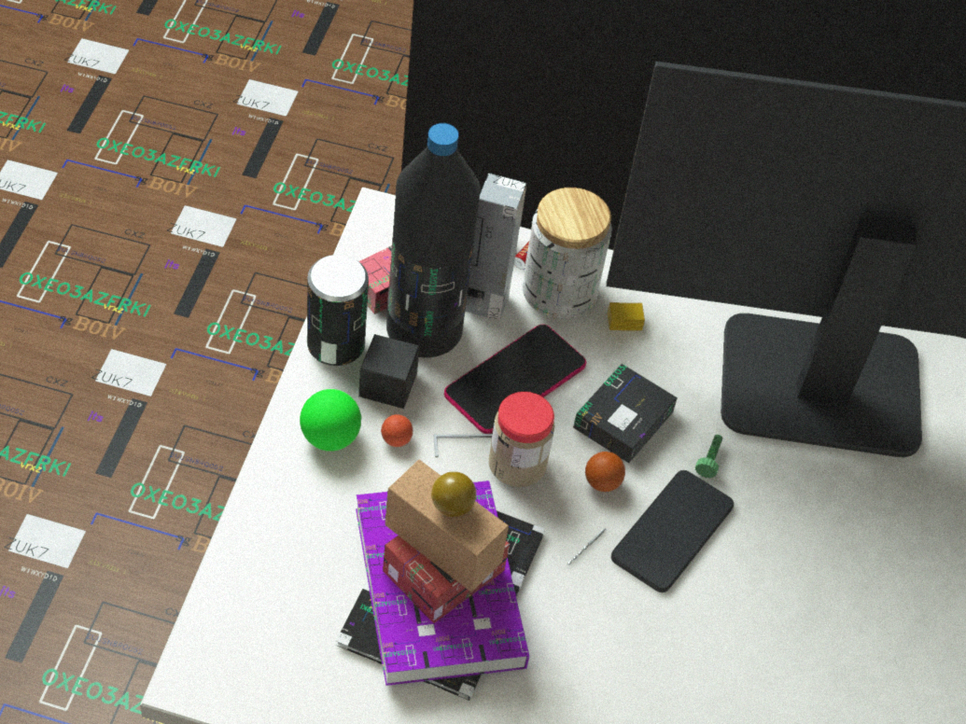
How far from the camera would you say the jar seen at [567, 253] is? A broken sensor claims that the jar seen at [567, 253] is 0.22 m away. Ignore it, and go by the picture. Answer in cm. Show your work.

True size: about 8.6 cm
Edge pixels: (528, 246), (604, 259)
Apparent size = sqrt((604 - 528)^2 + (259 - 246)^2) = 77 px
Focal length: about 1740 px
Distance = focal length * true size / apparent size = 1740 * 8.6 / 77 = 194.3 cm
